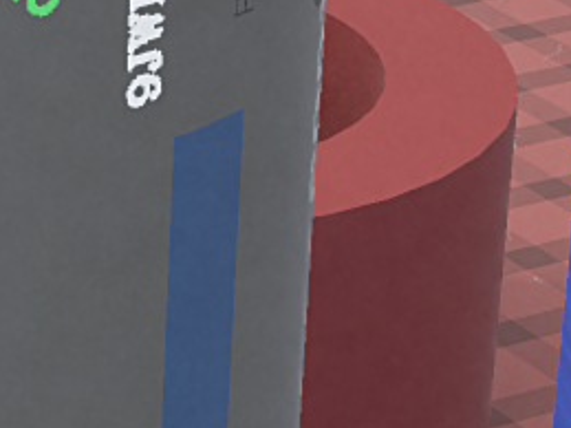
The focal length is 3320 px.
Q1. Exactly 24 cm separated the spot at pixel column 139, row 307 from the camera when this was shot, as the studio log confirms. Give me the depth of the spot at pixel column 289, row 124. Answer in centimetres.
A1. 25 cm

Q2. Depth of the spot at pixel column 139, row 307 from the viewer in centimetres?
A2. 24 cm

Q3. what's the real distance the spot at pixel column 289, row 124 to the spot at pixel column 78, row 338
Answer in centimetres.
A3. 2.5 cm

